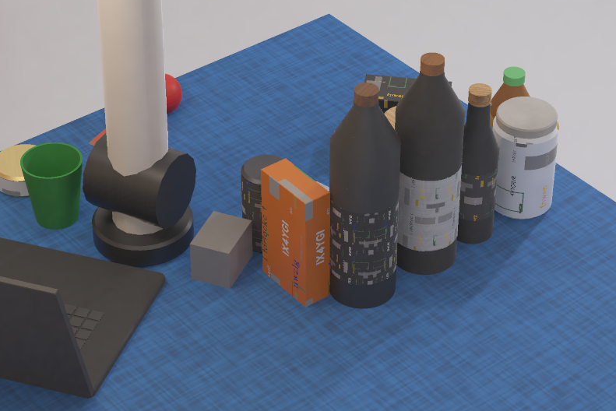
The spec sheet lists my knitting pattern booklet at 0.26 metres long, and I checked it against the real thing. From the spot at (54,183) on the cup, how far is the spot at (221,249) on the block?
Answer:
approximately 0.25 metres
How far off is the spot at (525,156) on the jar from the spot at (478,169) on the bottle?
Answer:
approximately 0.08 metres
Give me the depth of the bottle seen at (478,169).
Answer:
approximately 2.39 metres
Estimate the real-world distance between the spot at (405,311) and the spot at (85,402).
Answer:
approximately 0.43 metres
